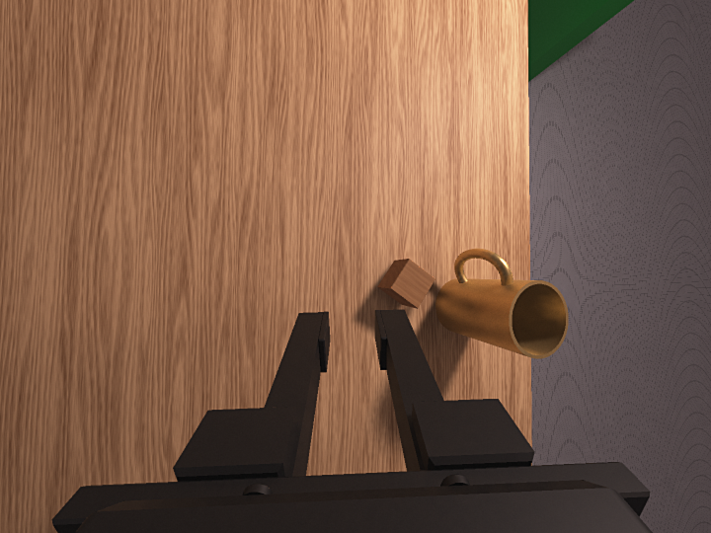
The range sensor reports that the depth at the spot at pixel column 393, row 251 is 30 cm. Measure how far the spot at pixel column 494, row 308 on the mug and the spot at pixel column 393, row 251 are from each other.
approx. 12 cm
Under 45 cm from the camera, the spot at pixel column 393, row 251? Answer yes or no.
yes
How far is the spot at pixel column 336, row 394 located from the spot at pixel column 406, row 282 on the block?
approx. 14 cm
